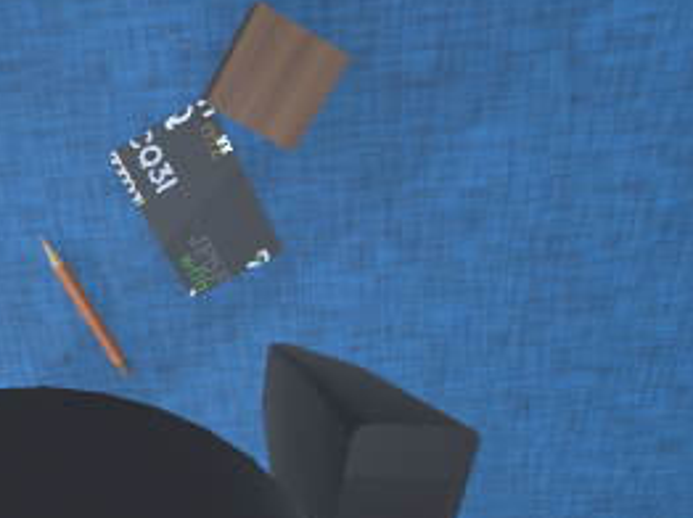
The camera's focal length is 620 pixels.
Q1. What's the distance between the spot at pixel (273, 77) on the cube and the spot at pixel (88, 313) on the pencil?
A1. Approximately 148 millimeters

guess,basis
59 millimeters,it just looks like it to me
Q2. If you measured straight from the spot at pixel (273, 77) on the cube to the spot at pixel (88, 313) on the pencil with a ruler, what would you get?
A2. Approximately 148 millimeters

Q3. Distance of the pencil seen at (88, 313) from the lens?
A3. Approximately 302 millimeters

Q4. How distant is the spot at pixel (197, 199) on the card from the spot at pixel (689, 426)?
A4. Approximately 307 millimeters

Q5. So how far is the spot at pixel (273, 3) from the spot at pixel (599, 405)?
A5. Approximately 281 millimeters

